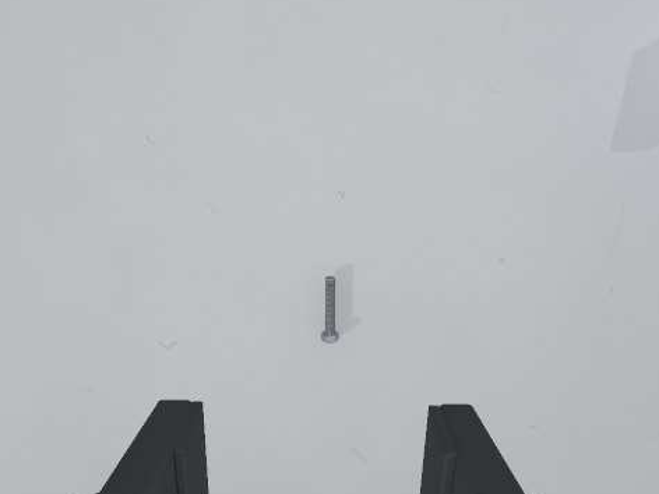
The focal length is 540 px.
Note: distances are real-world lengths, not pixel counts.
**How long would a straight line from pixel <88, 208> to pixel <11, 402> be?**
Roughly 6.8 cm

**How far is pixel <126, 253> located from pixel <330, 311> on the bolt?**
Roughly 6 cm

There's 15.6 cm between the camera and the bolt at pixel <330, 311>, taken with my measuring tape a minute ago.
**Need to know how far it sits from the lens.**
15.6 cm

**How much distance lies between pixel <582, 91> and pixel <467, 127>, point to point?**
Roughly 3.1 cm

